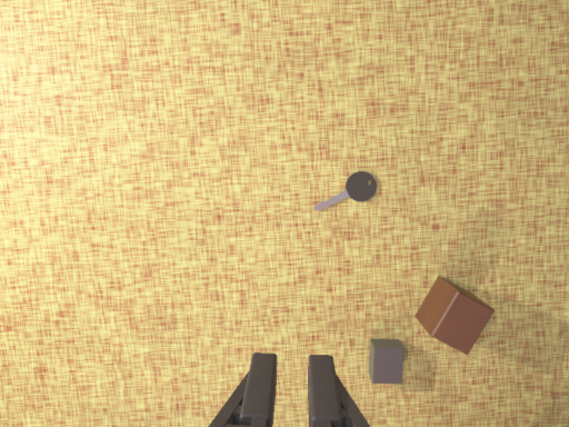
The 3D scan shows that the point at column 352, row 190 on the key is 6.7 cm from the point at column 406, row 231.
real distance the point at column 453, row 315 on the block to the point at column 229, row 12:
33.8 cm
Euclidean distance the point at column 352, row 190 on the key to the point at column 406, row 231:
6.7 cm
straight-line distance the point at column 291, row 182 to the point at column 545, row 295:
27.5 cm
